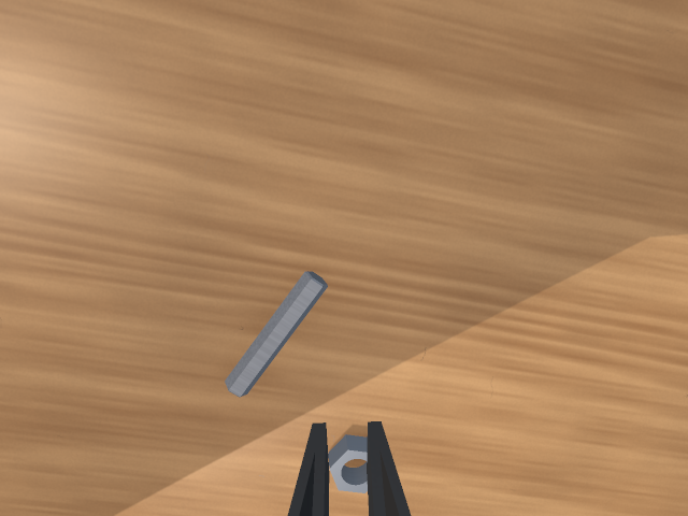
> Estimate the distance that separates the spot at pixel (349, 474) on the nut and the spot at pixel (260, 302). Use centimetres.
Looks like 6.9 centimetres.
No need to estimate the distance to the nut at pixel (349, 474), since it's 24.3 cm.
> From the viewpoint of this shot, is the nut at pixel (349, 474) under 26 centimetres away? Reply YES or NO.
YES
